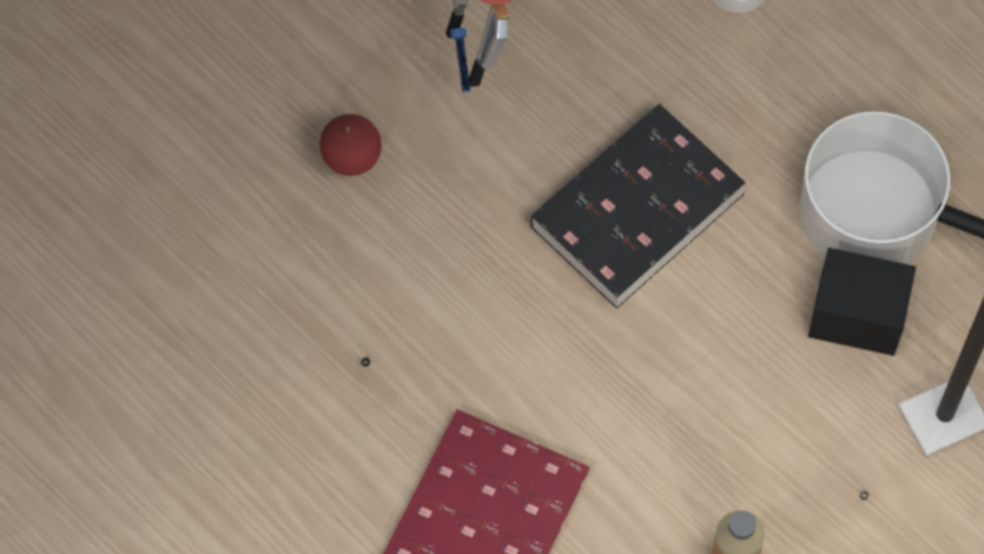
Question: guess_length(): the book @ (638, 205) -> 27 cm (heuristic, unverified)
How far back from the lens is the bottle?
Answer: about 267 cm

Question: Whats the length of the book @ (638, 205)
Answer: about 22 cm

